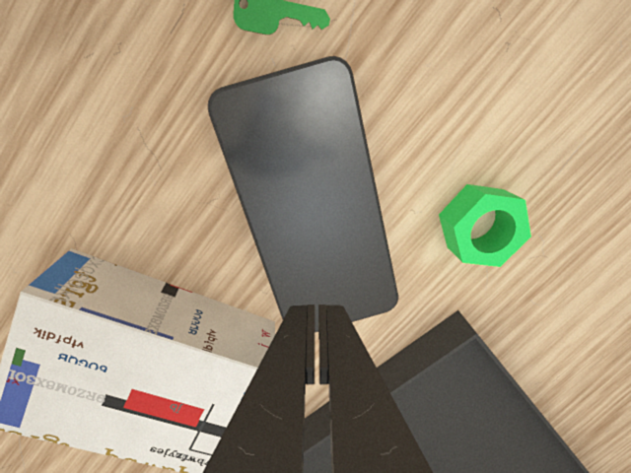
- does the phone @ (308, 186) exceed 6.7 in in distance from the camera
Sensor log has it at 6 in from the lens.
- no
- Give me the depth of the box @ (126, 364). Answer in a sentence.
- It's 5.5 in away.
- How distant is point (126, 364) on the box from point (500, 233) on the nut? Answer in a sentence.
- I get 6.2 in.
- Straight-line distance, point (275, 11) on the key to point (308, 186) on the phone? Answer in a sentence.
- I get 2.4 in.
